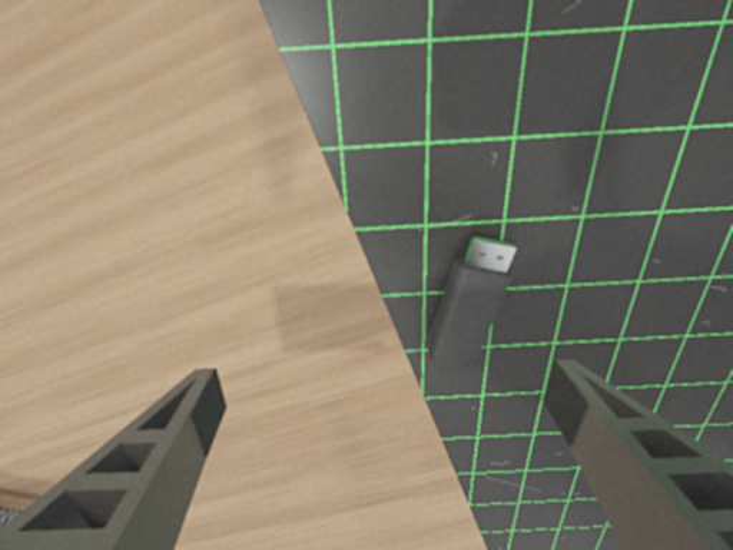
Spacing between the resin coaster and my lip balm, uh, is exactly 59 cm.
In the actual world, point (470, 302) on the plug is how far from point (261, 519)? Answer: About 16.5 cm apart.
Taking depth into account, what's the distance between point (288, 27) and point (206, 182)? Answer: 4.9 cm or so.
